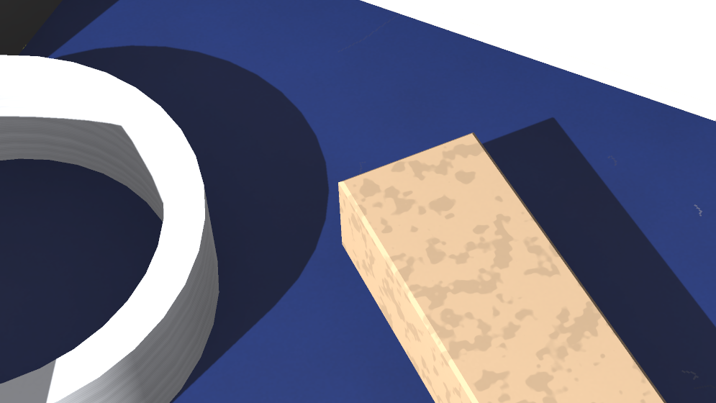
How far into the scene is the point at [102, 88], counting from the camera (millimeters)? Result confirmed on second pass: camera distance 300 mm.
300 mm
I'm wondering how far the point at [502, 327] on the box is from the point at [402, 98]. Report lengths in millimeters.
About 87 mm
